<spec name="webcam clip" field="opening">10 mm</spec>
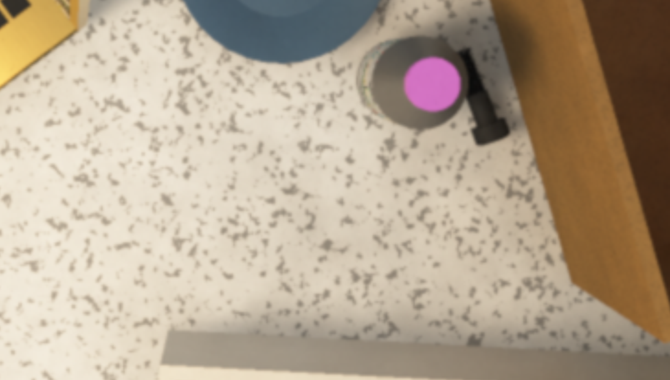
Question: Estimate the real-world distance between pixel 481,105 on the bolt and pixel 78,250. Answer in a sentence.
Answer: The distance is about 292 mm.

